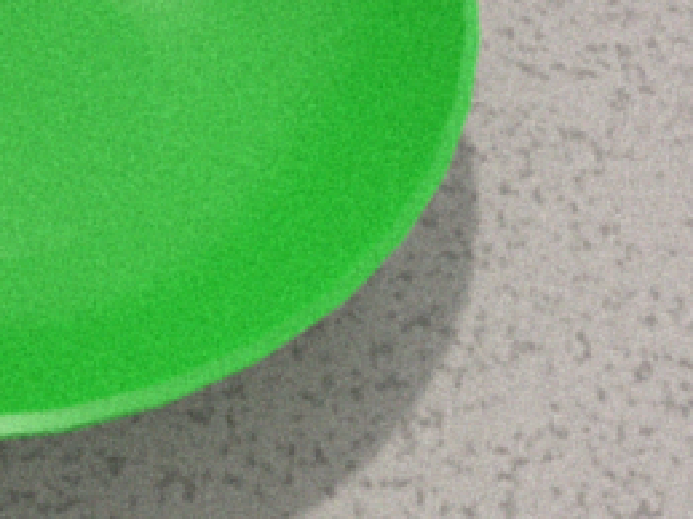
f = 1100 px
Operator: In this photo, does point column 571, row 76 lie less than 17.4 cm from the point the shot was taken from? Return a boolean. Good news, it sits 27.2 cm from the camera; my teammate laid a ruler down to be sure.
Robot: false
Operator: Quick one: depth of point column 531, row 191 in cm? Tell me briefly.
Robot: 25.4 cm from the camera.
